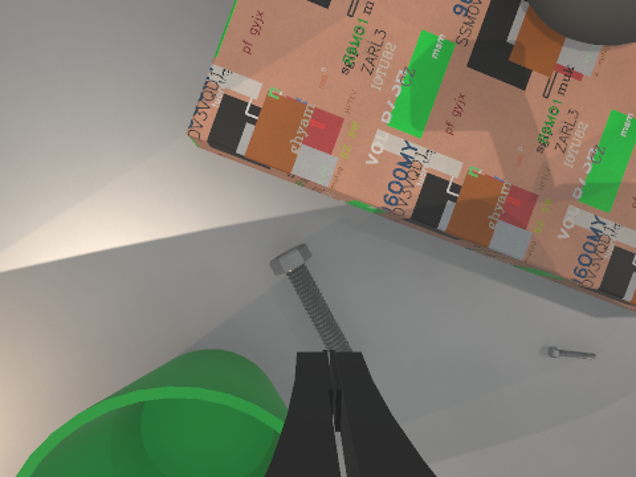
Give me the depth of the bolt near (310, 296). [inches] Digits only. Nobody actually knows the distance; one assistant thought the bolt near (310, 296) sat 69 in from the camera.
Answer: 7.7
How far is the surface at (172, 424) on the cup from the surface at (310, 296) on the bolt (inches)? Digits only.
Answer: 3.2
